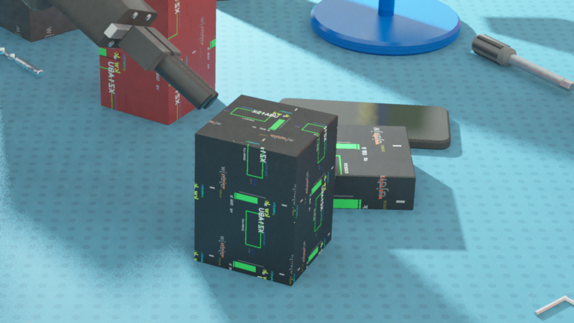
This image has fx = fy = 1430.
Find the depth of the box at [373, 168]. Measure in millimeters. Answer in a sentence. The camera is separated from the box at [373, 168] by 1051 mm.
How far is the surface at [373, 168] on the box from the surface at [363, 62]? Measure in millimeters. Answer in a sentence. Between the surface at [373, 168] on the box and the surface at [363, 62], the distance is 268 mm.
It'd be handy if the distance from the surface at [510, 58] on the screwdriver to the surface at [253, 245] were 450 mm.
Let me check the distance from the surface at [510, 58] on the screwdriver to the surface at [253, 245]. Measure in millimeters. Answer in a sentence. The distance from the surface at [510, 58] on the screwdriver to the surface at [253, 245] is 429 mm.
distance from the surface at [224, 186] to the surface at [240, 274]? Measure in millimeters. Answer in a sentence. A string stretched from the surface at [224, 186] to the surface at [240, 274] would measure 65 mm.
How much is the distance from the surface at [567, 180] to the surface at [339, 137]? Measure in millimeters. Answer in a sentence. A string stretched from the surface at [567, 180] to the surface at [339, 137] would measure 181 mm.
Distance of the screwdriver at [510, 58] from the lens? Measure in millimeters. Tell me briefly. The depth of the screwdriver at [510, 58] is 1288 mm.
